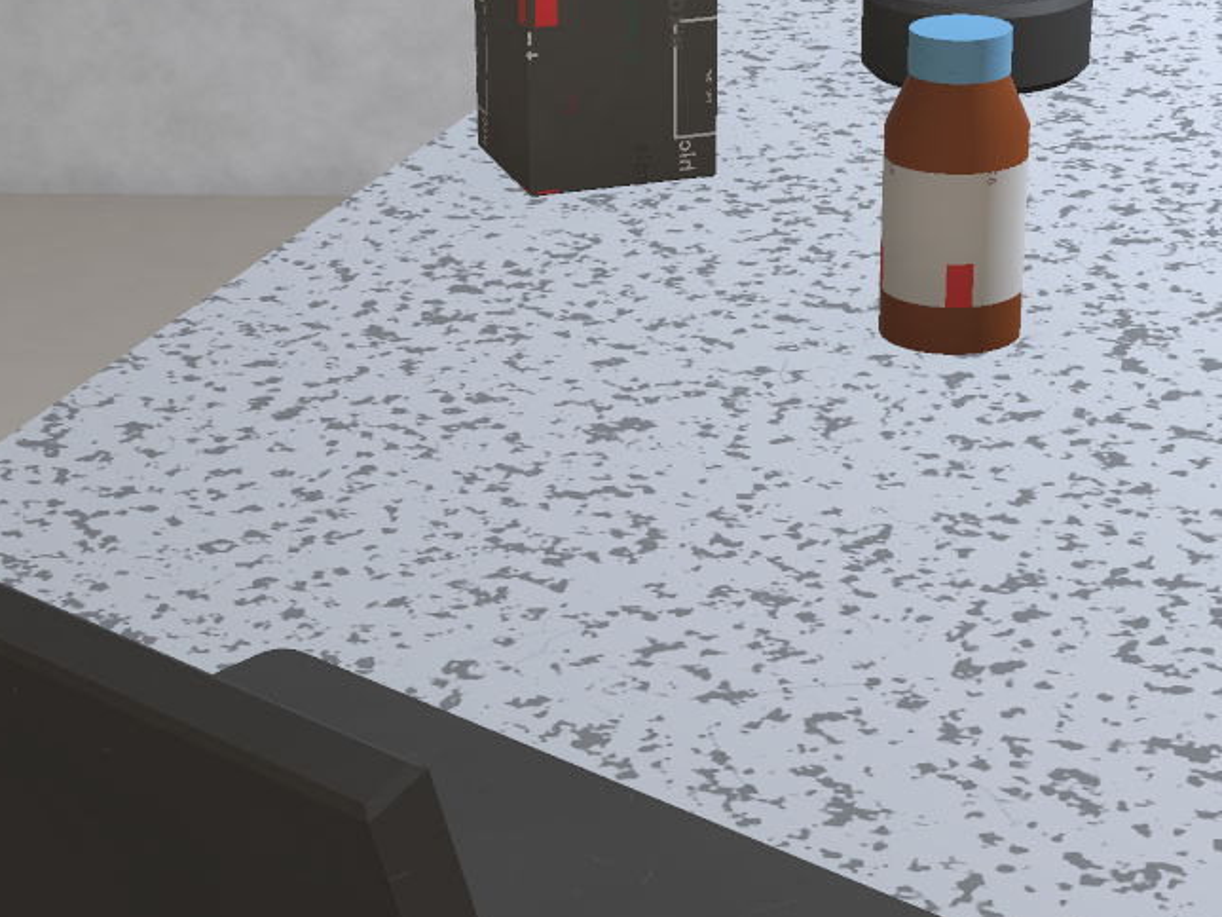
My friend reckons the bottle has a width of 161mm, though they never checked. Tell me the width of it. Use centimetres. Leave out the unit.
4.3
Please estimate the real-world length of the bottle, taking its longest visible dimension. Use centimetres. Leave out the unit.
10
